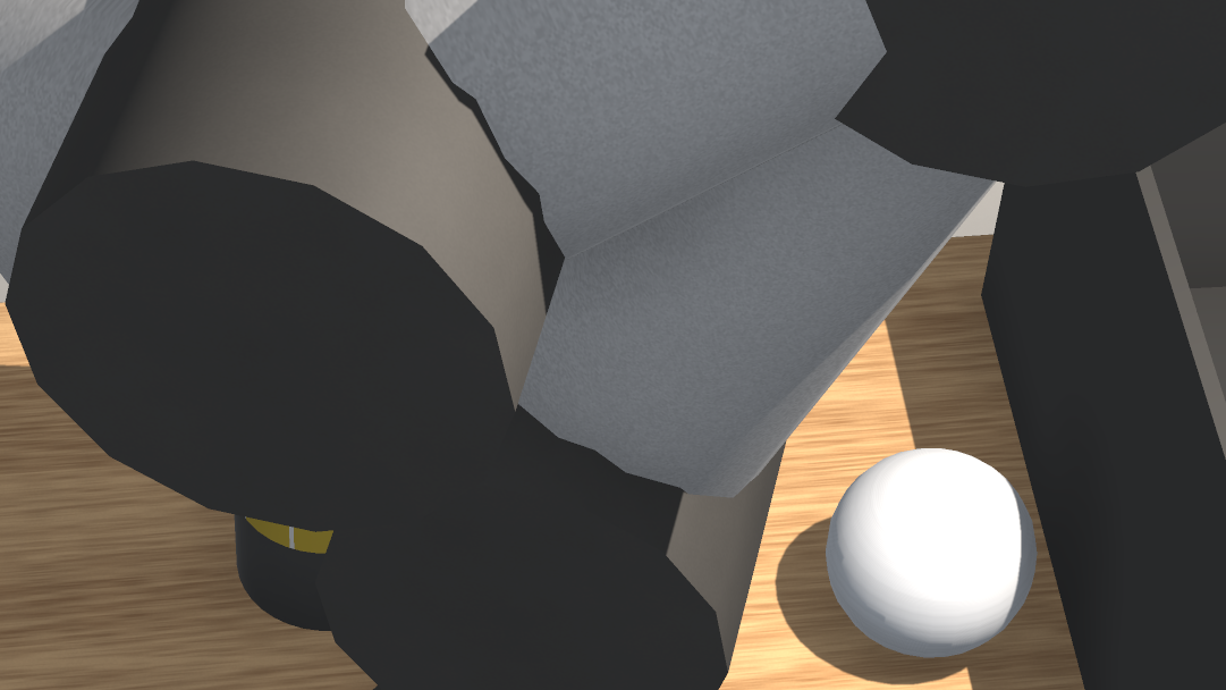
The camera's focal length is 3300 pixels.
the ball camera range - 1018 millimeters.
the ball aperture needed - 66 millimeters.
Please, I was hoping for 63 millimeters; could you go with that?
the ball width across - 66 millimeters.
